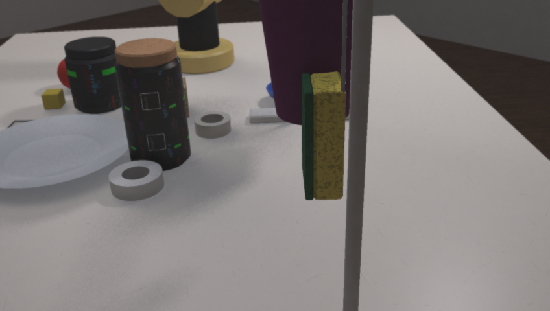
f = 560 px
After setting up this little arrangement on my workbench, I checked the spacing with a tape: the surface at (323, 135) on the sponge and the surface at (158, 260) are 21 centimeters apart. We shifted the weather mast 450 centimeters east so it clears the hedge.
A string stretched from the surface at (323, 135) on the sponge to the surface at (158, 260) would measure 21 centimeters.
